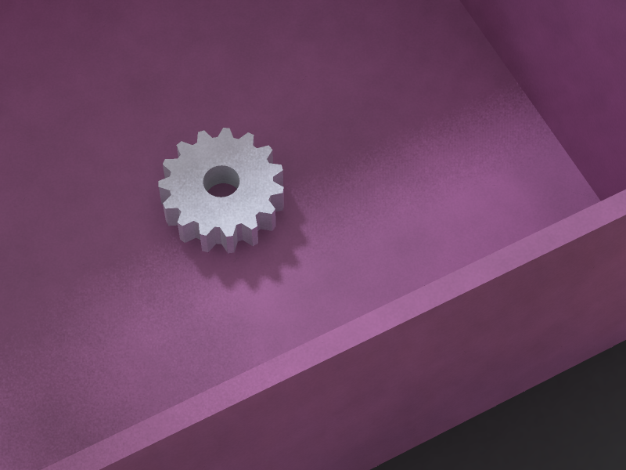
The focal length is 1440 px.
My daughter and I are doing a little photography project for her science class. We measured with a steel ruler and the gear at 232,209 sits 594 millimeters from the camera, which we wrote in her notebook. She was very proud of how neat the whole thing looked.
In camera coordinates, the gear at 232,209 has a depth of 594 millimeters.
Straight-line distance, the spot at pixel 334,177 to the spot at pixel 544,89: 98 millimeters.
